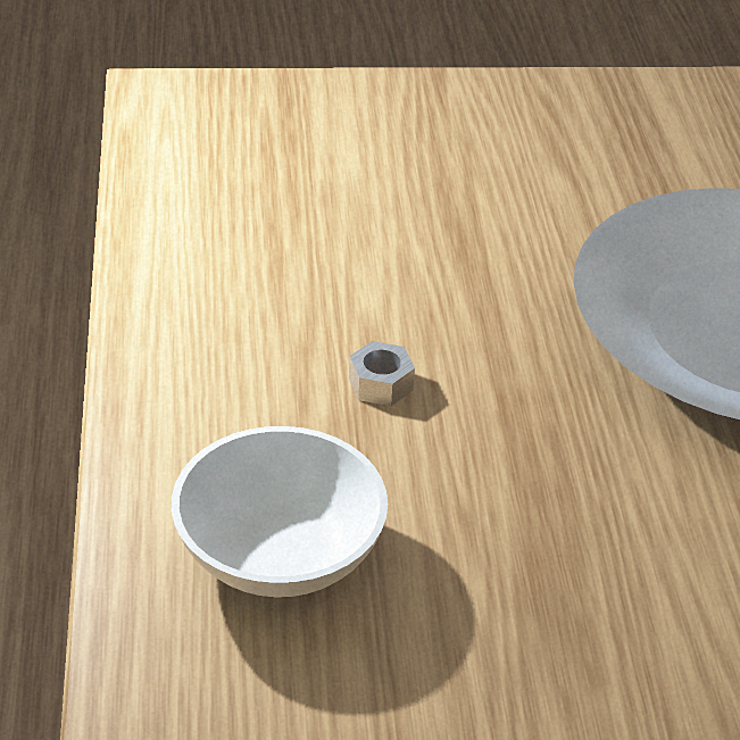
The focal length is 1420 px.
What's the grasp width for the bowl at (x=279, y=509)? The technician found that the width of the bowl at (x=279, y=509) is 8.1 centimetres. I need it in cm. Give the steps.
Actual size = 8.1 cm (your figure)
So the width is 8.1 cm.
